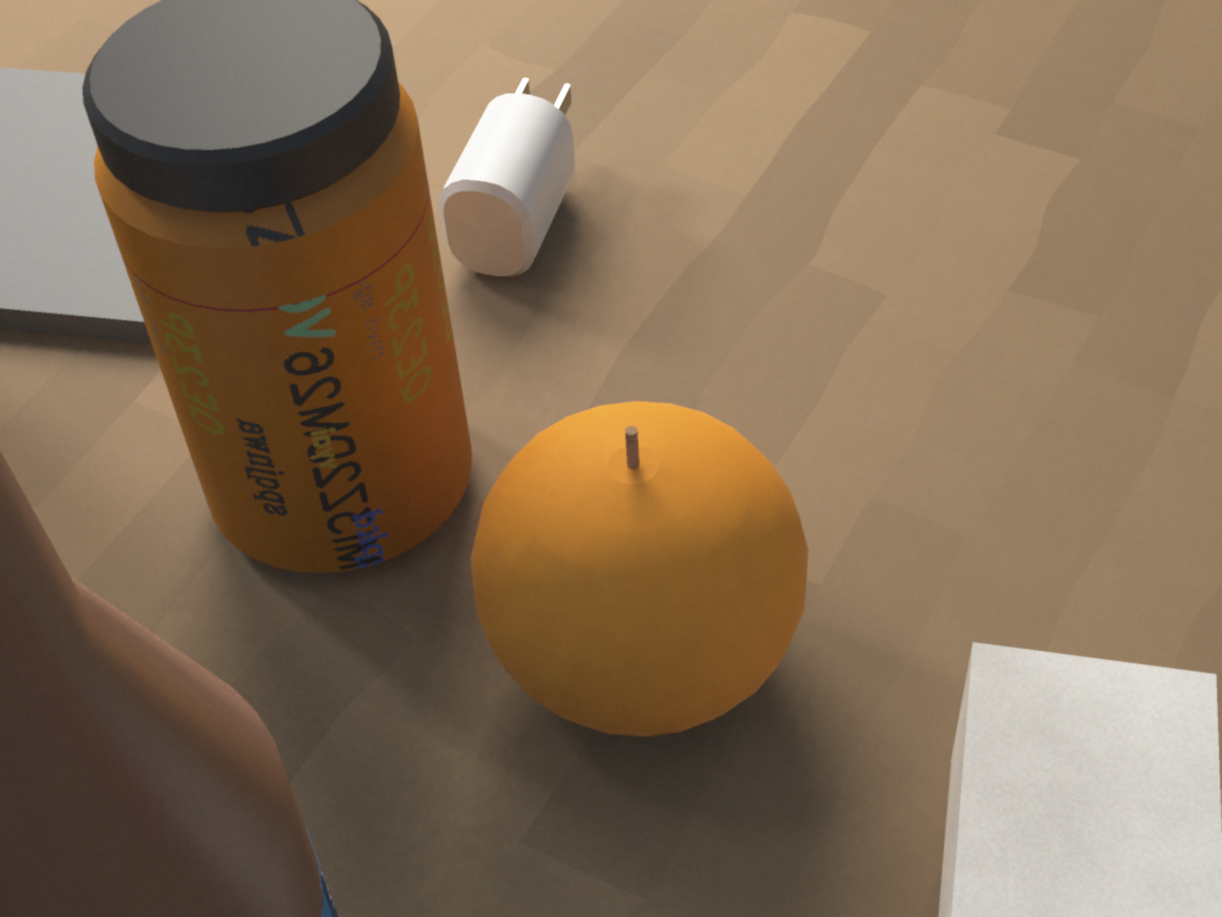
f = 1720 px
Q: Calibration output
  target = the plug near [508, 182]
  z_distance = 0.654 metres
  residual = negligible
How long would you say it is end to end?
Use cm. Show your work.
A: Distance ≈ 65.4 cm, as given
Edge pixels: (468, 267), (546, 101)
Apparent size = √((546 − 468)² + (267 − 101)²) = 183 px
True size = distance × apparent size / focal length = 65.4 × 183 / 1720 = 7.0 cm
